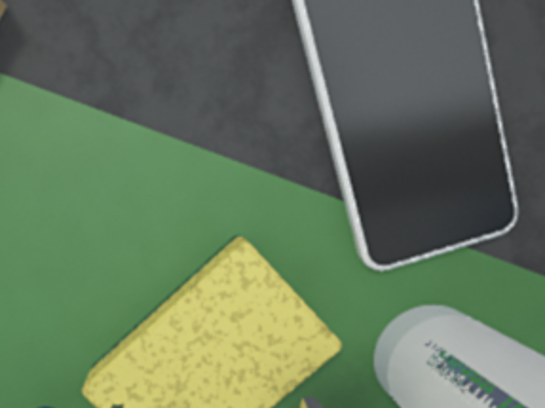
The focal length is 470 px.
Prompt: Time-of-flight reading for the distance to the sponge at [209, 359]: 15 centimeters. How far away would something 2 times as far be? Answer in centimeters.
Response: 30

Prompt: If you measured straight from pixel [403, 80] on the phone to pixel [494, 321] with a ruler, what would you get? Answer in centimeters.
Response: 10

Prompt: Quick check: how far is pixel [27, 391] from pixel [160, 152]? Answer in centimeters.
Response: 10

